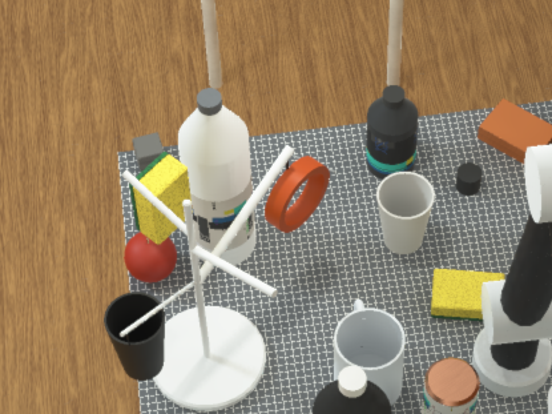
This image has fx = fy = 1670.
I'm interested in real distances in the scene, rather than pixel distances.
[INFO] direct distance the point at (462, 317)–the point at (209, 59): 1.45 metres
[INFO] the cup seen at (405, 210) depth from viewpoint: 2.25 metres
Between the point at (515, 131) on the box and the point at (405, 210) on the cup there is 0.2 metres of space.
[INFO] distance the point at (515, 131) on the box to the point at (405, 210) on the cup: 0.2 metres
